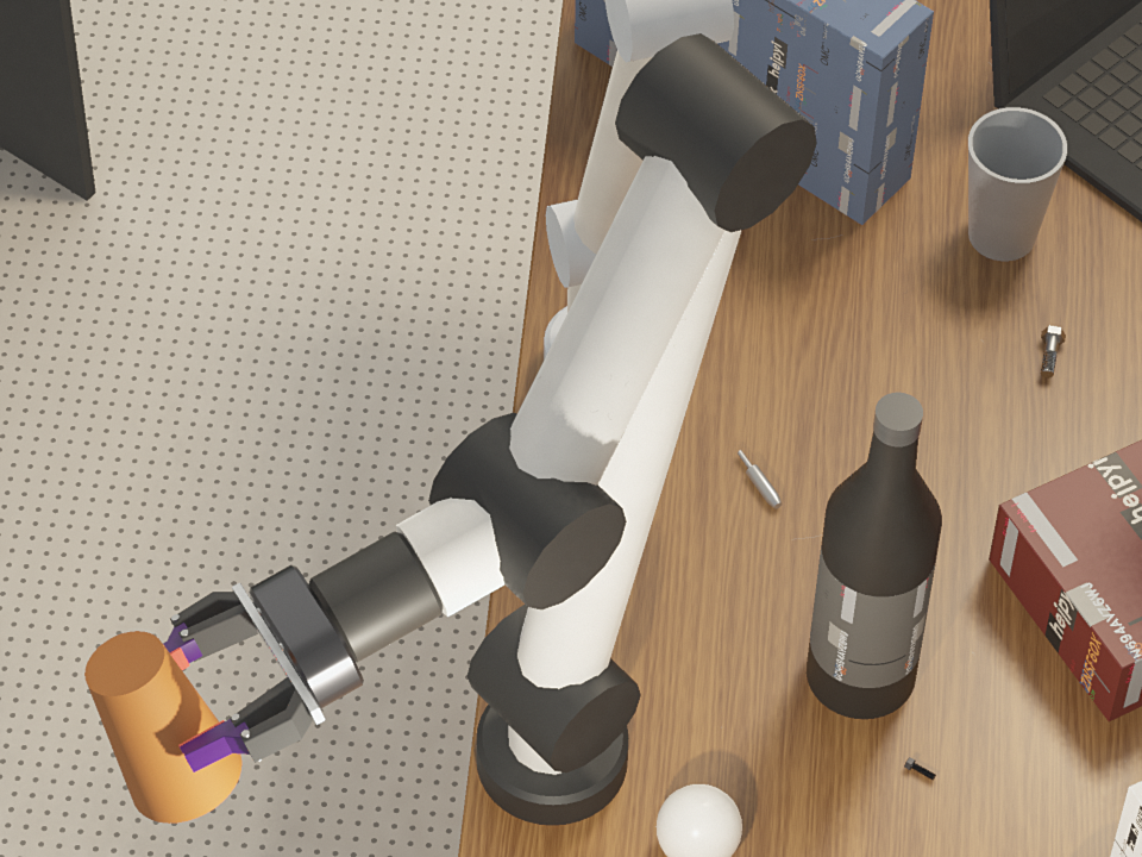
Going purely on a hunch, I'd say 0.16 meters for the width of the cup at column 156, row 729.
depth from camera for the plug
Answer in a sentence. Along the camera's viewing axis, the plug is 2.64 meters out.
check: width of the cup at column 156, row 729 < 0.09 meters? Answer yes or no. Yes.
